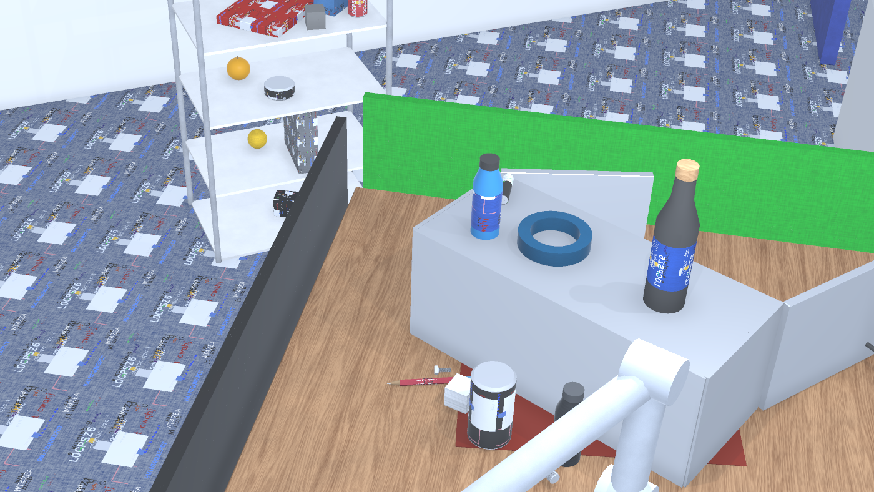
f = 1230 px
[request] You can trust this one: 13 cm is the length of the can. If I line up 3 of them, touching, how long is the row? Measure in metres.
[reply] 0.39 m
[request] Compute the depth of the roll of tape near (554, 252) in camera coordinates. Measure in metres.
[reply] approximately 1.78 m
